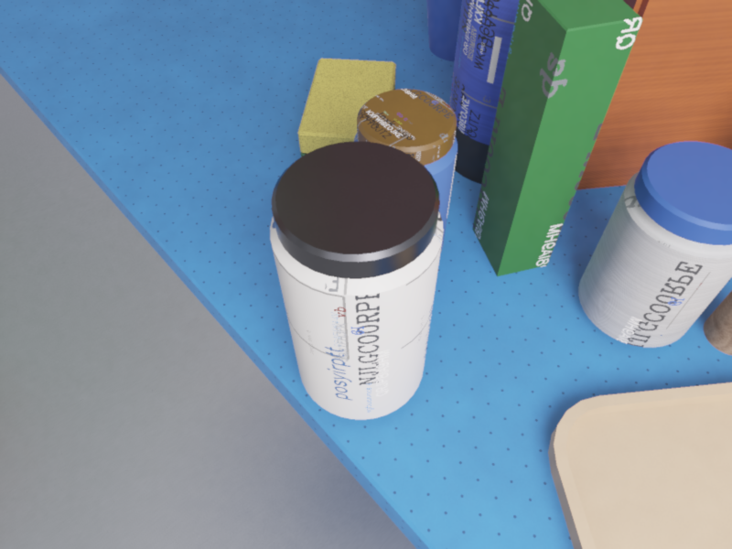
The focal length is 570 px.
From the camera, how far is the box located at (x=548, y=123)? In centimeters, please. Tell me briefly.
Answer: About 29.5 cm from the camera.
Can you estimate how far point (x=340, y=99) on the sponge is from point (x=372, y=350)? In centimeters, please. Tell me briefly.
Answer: Looks like 28.4 cm.
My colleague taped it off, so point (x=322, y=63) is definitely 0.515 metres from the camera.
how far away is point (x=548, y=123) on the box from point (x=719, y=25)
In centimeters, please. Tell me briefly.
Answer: 15.4 cm
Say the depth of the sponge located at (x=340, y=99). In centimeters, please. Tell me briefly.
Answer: 48.2 cm from the camera.
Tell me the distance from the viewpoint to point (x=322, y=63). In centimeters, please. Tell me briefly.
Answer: 51.5 cm.
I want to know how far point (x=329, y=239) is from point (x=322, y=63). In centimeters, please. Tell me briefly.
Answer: I get 34.3 cm.
